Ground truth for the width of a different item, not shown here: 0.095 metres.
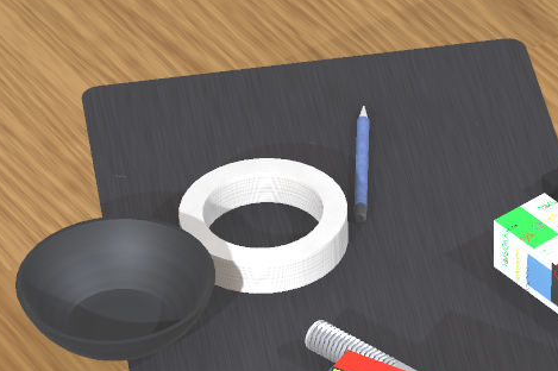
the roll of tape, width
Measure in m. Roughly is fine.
0.1 metres
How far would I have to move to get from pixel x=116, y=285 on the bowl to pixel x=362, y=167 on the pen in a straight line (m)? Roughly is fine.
0.2 metres
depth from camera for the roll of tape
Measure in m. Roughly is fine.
2.2 metres
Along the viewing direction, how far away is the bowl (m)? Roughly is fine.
2.2 metres
